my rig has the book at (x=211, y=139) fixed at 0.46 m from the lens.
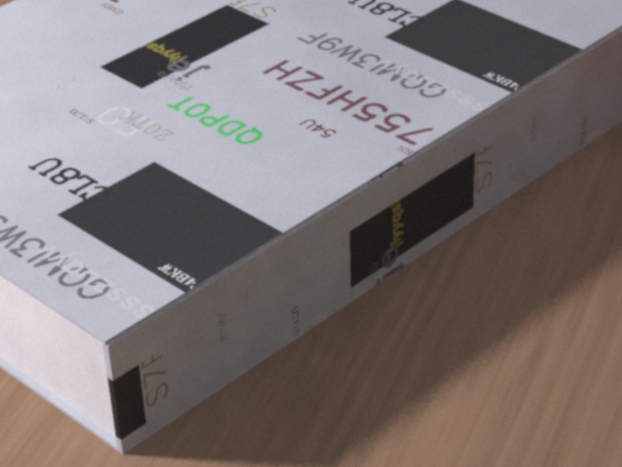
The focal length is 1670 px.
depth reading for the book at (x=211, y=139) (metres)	0.46
